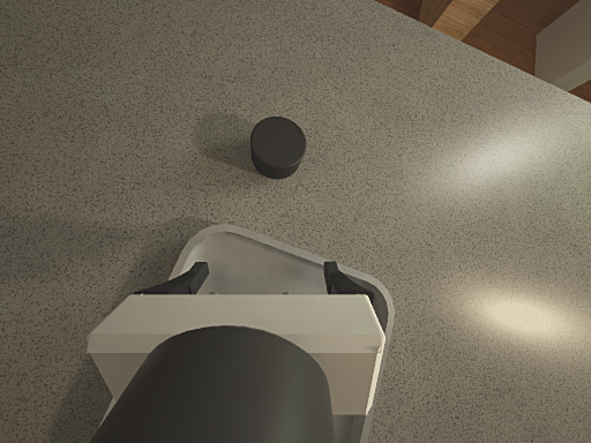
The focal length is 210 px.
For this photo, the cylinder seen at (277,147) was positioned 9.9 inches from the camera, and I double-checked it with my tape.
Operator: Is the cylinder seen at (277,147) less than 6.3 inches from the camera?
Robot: nope
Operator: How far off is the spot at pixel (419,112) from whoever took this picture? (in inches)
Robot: 13.7 inches
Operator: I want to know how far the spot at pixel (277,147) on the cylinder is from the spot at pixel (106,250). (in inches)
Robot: 8.7 inches
